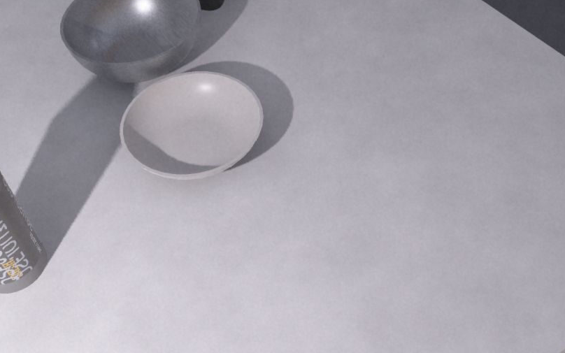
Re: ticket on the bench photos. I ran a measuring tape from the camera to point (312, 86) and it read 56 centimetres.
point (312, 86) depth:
56 centimetres
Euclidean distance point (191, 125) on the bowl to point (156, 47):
10 centimetres
